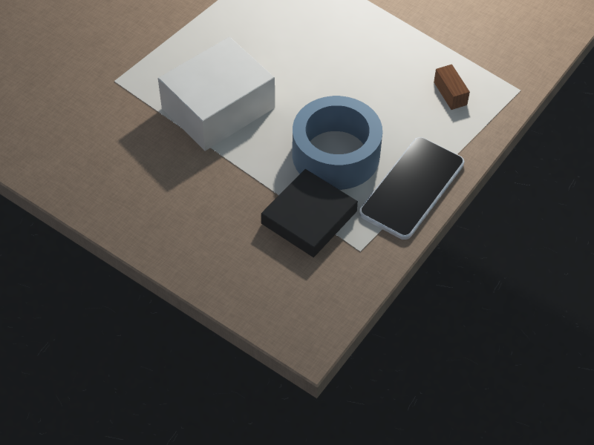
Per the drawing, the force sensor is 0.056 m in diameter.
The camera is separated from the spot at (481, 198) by 2.5 m.
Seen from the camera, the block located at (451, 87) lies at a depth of 1.45 m.
